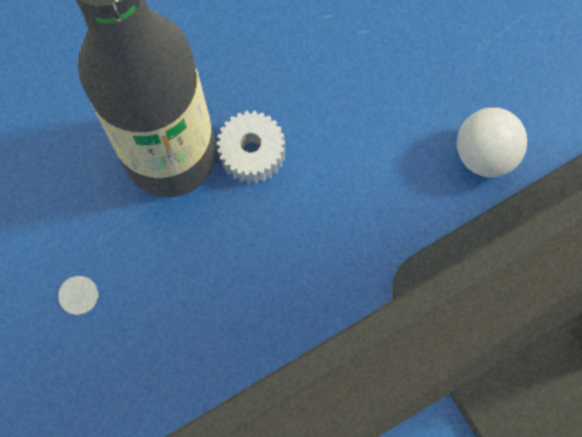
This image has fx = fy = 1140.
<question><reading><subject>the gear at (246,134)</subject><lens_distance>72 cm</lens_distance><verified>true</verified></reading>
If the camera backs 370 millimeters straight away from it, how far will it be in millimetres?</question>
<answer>It works out to 1090 millimeters.</answer>
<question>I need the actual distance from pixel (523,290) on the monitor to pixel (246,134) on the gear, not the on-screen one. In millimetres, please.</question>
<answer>396 millimeters</answer>
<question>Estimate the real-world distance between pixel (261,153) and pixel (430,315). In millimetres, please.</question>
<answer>It comes to 445 millimeters.</answer>
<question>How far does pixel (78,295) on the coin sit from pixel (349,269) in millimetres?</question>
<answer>I get 169 millimeters.</answer>
